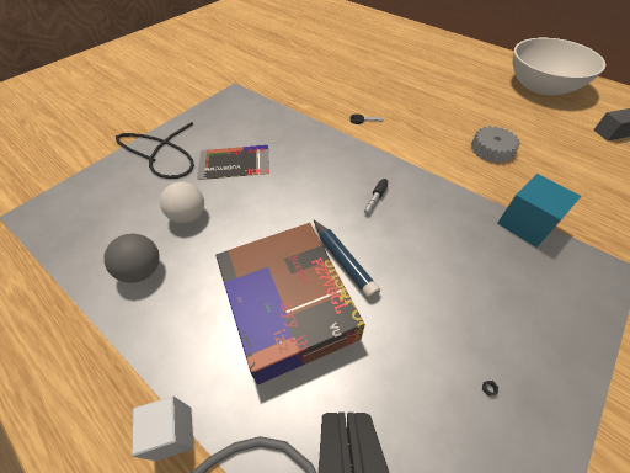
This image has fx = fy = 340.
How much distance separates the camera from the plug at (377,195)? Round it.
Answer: ~0.37 m
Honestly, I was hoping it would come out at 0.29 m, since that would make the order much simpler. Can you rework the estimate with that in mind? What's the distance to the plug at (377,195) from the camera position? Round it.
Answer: ~0.37 m
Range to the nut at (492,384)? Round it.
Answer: ~0.25 m
